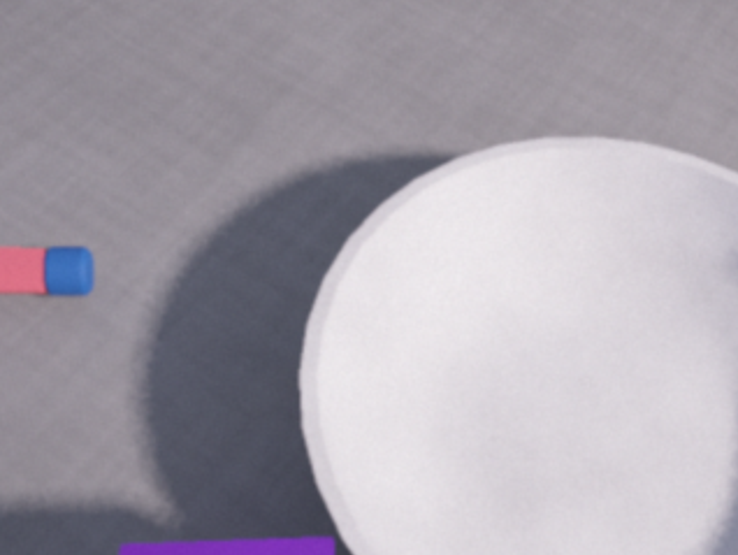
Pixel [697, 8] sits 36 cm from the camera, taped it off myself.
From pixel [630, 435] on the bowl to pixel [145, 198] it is 15 cm.
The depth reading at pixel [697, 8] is 36 cm.
